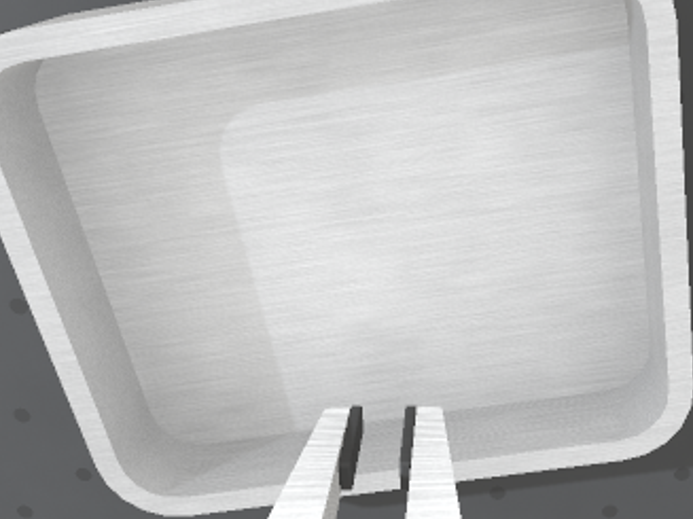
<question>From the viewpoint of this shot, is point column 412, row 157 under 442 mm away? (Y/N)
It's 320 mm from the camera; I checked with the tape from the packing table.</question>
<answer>Y</answer>
